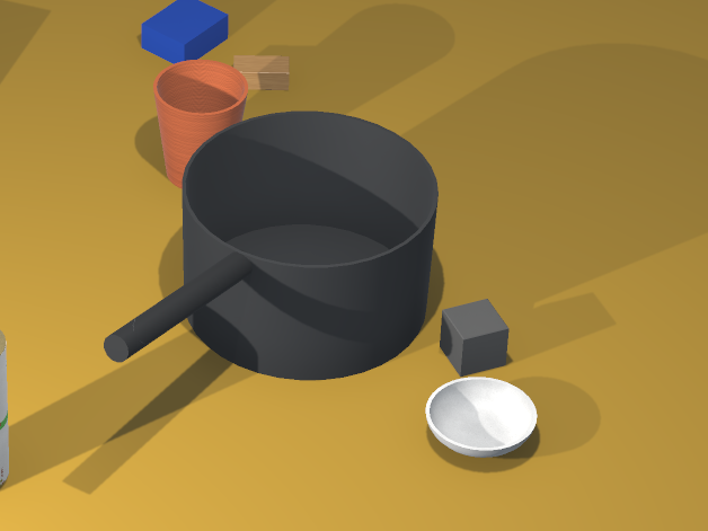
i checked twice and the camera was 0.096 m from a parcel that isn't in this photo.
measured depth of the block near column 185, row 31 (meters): 3.04
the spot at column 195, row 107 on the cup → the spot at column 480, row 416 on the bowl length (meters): 0.41
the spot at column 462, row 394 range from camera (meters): 2.7
